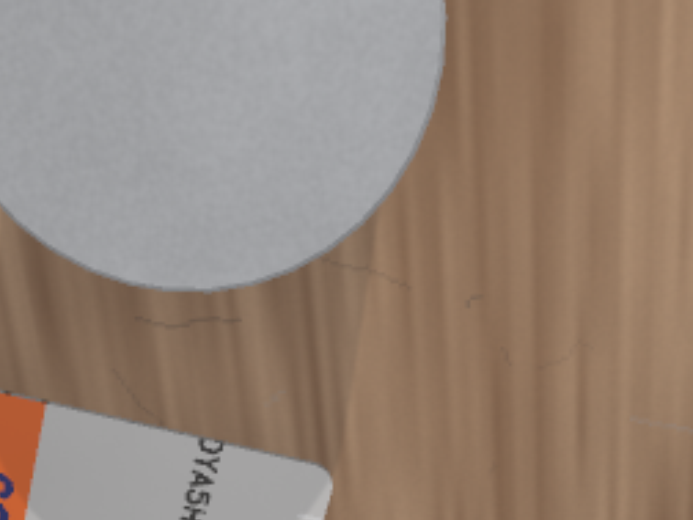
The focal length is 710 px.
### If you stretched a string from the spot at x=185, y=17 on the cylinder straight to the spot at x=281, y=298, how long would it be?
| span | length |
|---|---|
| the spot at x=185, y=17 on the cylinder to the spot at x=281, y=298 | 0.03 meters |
0.03 meters.

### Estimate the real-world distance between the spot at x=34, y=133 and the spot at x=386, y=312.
Approximately 0.04 meters.

